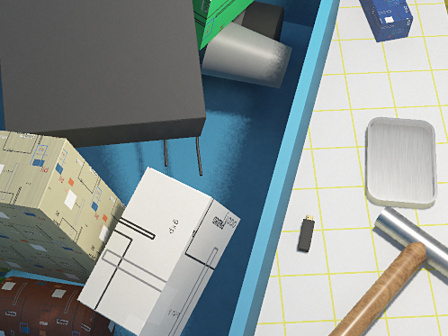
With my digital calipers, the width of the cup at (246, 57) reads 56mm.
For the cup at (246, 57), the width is 56mm.
